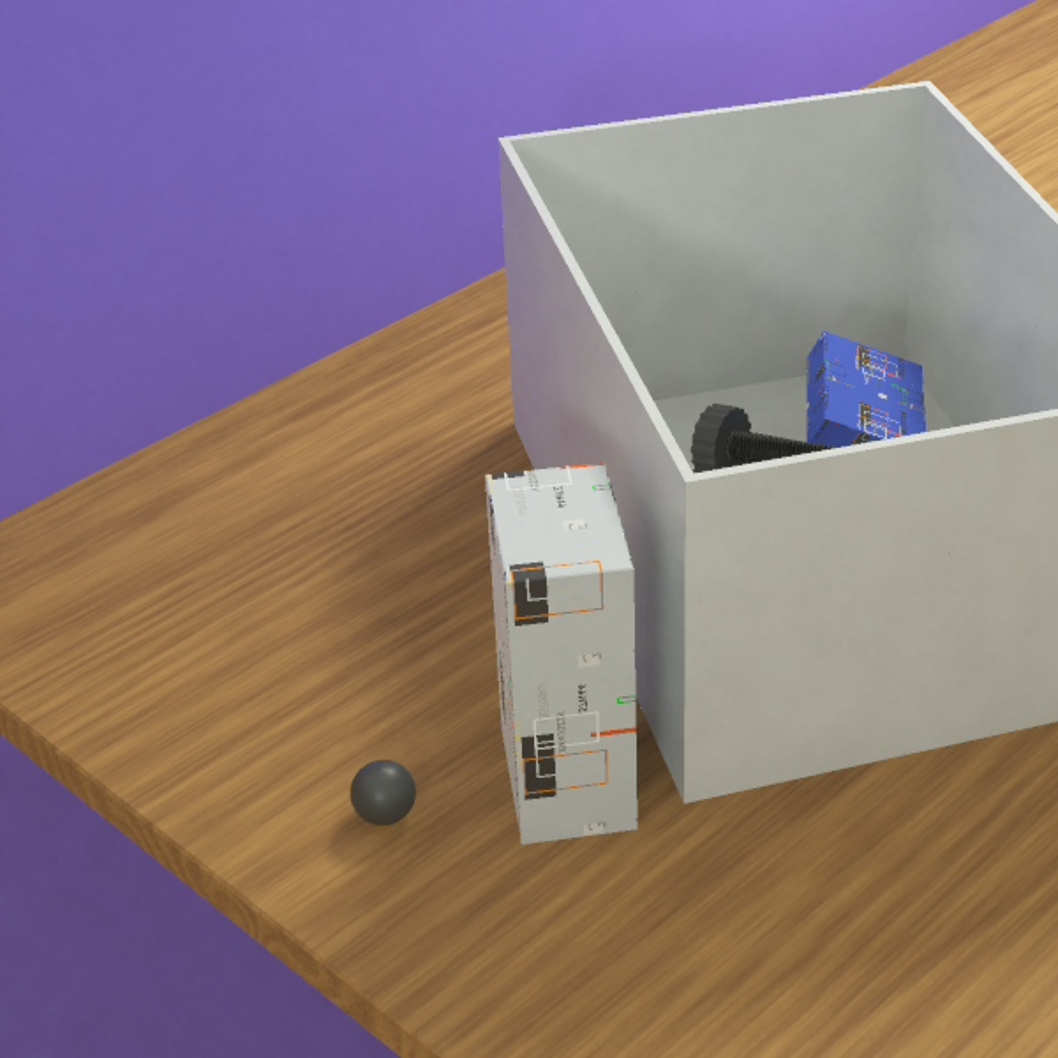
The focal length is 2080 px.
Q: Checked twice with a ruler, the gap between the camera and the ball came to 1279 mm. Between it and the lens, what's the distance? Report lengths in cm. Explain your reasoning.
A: Depth ≈ 127.9 cm (given)
So the depth is 127.9 cm.
